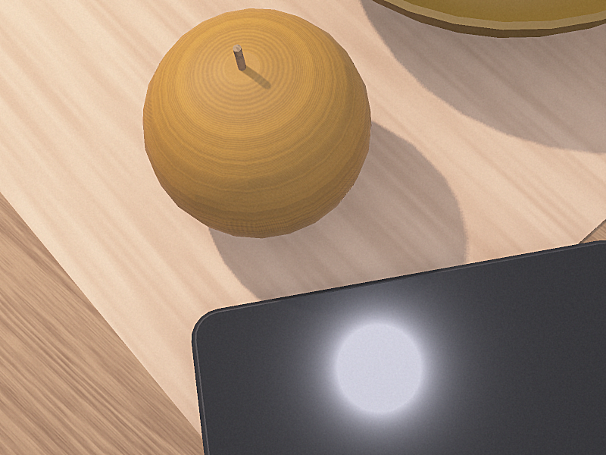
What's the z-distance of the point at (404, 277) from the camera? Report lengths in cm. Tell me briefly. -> 33 cm, roughly.
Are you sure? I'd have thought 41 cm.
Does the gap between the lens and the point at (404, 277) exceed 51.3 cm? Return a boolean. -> false
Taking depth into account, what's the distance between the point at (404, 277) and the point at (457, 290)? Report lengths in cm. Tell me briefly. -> Somewhere around 1.8 cm.
